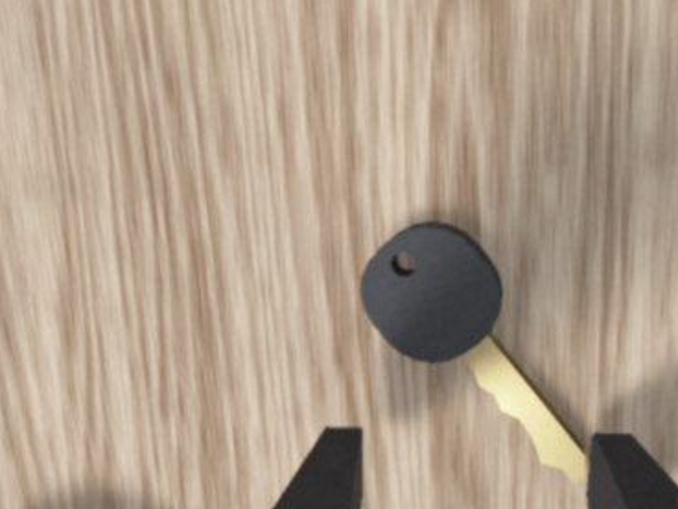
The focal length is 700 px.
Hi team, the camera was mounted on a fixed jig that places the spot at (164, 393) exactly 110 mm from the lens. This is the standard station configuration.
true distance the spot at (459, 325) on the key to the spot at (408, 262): 11 mm
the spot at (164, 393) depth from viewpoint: 110 mm
